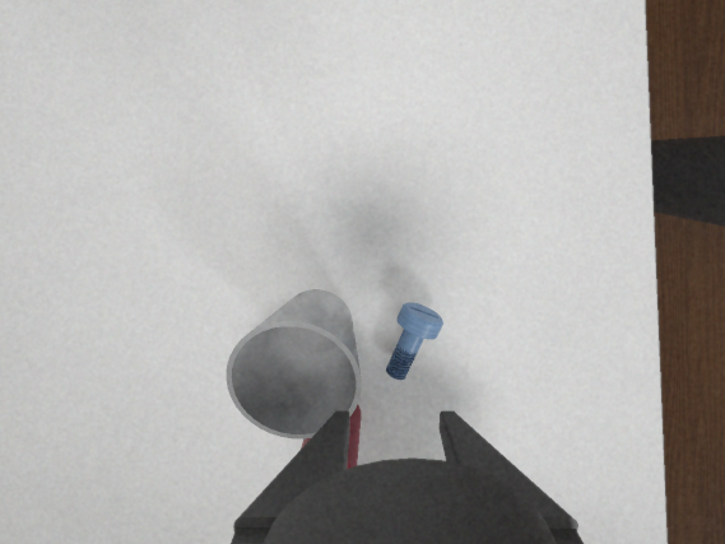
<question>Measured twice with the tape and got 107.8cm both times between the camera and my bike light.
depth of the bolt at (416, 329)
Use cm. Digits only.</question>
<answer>24.4</answer>
